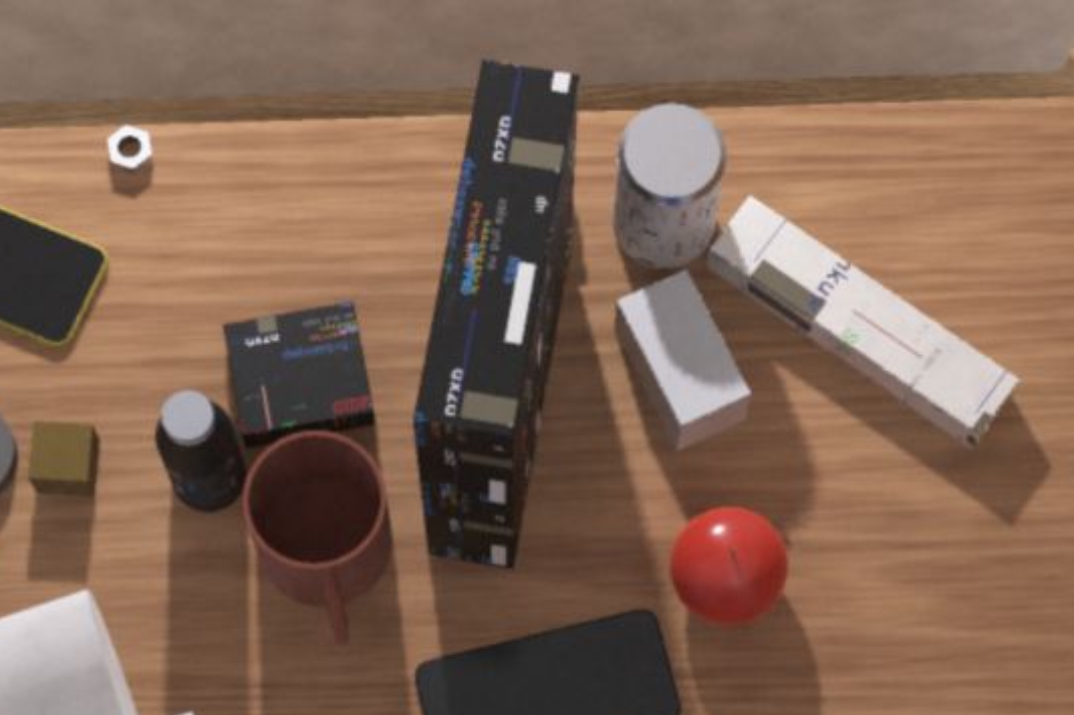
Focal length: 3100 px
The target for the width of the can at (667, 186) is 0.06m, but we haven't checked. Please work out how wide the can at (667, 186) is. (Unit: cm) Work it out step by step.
Distance ≈ 187.8 cm
Endpoints: (615, 181), (719, 190)
Size in the image = √((719 − 615)² + (190 − 181)²) = 104 px
True size = distance × size in the image ÷ focal length = 187.8 × 104 ÷ 3100 = 6.3 cm
